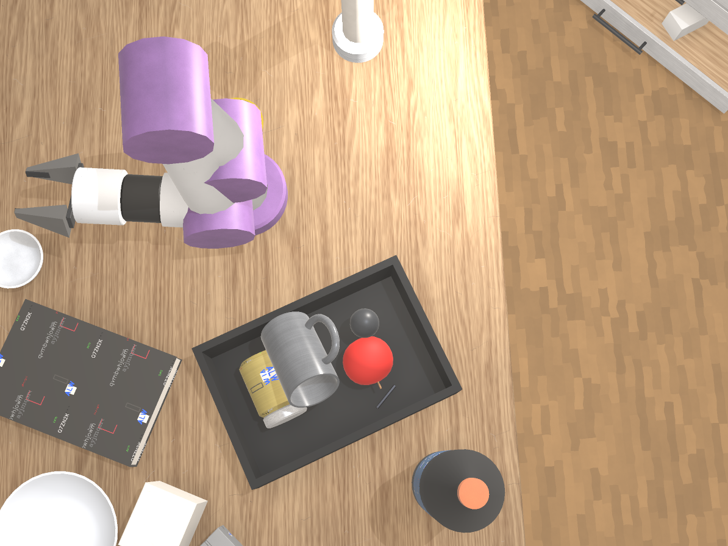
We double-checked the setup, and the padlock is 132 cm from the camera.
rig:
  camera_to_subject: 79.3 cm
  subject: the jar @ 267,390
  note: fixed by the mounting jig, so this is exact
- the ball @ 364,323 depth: 79.9 cm
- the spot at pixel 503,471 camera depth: 82.4 cm
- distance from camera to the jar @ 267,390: 79.3 cm
